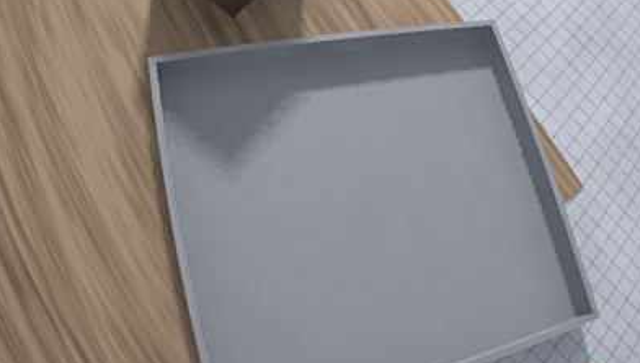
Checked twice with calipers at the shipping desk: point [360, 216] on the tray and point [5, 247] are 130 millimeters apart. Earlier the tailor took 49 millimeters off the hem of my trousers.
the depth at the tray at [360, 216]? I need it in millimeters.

208

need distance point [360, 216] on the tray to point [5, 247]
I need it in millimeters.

130

